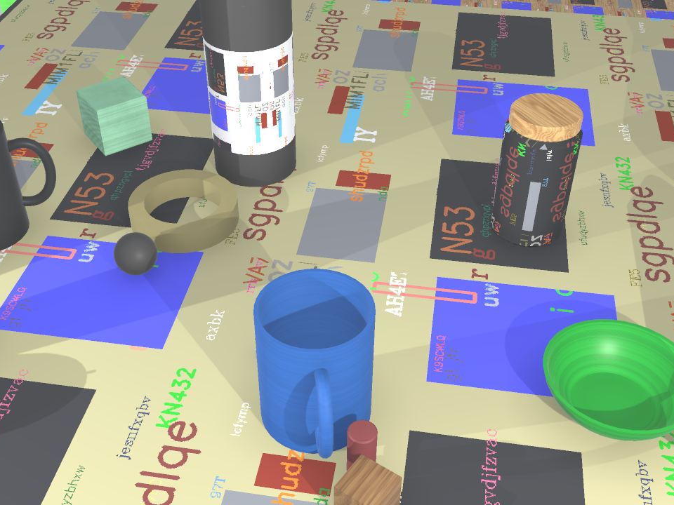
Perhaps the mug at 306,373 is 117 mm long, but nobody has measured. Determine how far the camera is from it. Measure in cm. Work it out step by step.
Actual span ≈ 13.8 cm
Opposite edges: (314, 268), (314, 453)
Span in pixels = 453 - 268 = 185 px
Focal length ≈ 880 px
Depth = focal length * actual span / span in pixels = 880 * 13.8 / 185 = 65.6 cm
